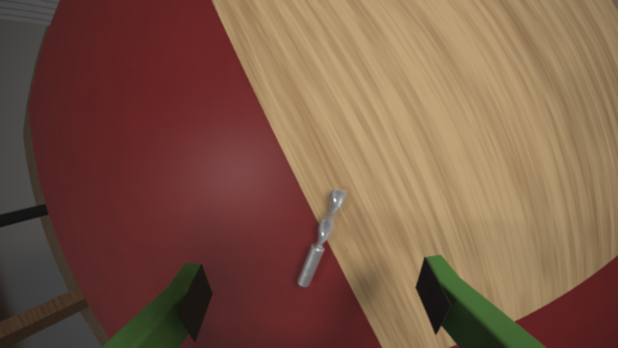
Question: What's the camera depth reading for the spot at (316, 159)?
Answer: 15.9 cm

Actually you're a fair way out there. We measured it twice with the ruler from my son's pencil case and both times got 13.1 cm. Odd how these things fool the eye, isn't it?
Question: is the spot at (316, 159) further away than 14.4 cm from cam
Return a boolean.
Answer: false

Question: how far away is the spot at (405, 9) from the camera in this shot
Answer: 10.4 cm

